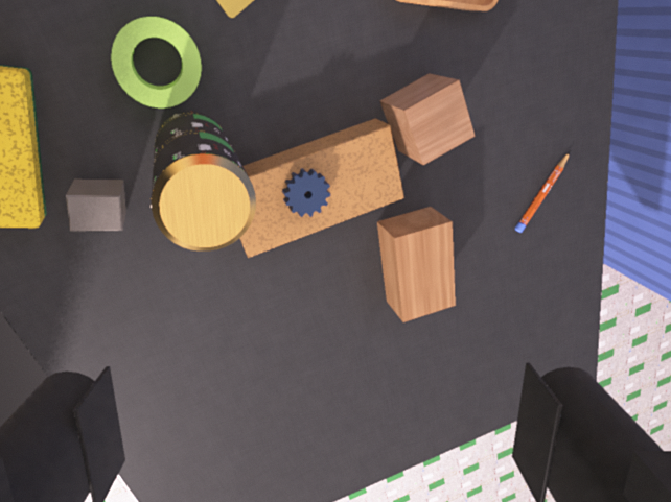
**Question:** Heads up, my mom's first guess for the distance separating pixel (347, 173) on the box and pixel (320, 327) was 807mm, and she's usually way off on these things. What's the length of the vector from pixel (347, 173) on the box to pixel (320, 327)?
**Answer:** Roughly 164mm in a straight line.

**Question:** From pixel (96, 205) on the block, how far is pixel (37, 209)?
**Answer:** Roughly 43mm.

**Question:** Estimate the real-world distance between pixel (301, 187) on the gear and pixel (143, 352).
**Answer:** Close to 207mm.

